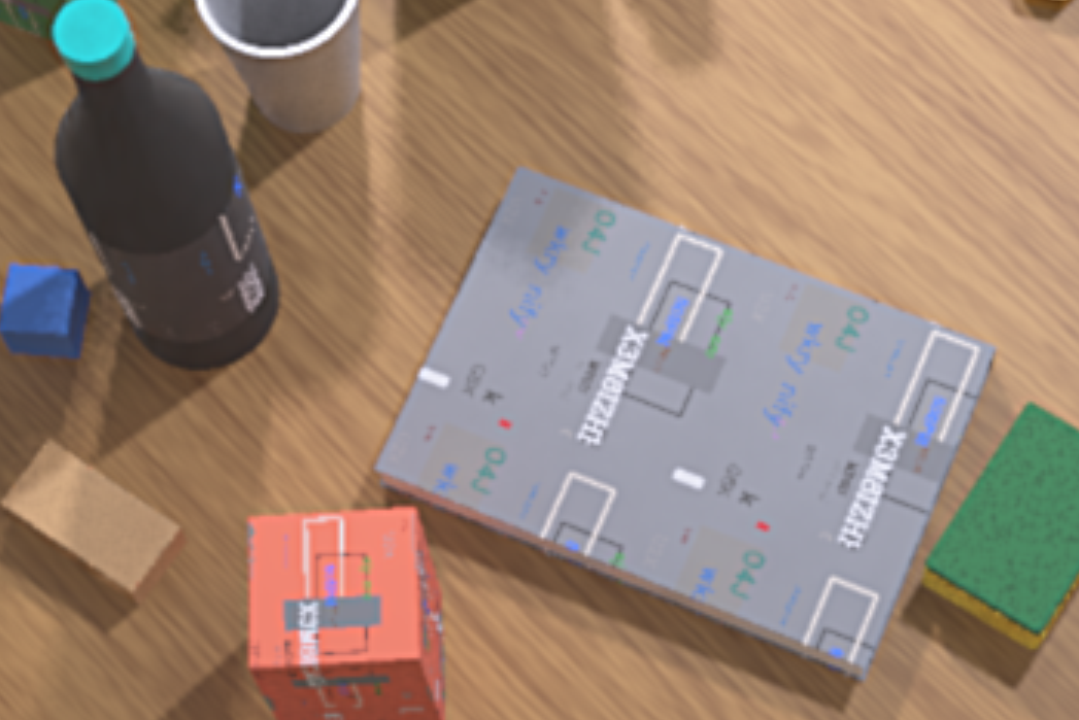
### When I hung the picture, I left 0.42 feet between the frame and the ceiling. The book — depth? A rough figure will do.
5 feet

